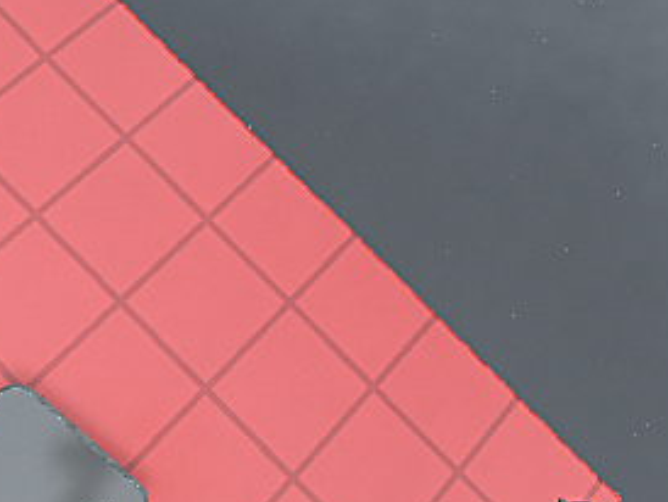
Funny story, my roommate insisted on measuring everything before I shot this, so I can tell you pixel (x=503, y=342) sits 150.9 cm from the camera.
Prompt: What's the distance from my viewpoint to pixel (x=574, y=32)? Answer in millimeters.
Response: 1667 mm

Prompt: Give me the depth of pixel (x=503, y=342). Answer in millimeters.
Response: 1509 mm

